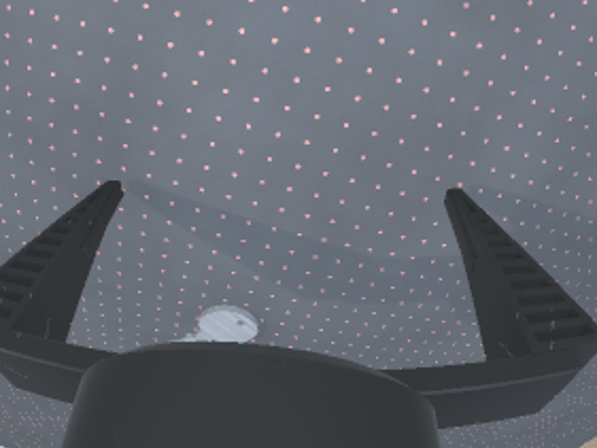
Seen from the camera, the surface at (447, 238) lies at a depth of 157 millimetres.
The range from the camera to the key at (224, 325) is 187 millimetres.
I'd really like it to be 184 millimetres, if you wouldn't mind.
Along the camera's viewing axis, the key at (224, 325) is 187 millimetres out.
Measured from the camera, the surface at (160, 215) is 148 millimetres away.
